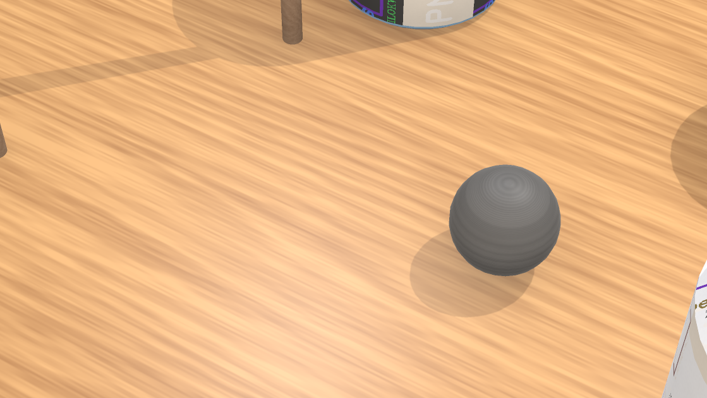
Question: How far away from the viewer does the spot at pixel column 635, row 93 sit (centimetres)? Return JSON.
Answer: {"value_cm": 56}

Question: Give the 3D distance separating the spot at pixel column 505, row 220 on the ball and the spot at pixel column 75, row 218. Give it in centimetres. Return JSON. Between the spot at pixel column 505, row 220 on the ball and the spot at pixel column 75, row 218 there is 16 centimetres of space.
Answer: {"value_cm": 16}

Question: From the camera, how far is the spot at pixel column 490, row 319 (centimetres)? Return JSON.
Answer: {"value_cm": 47.7}

